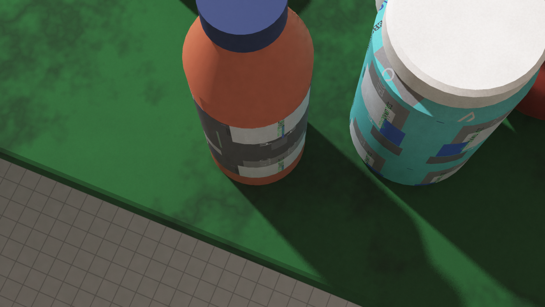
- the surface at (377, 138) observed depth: 312 millimetres
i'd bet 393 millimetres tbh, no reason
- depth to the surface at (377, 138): 312 millimetres
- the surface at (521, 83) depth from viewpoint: 243 millimetres
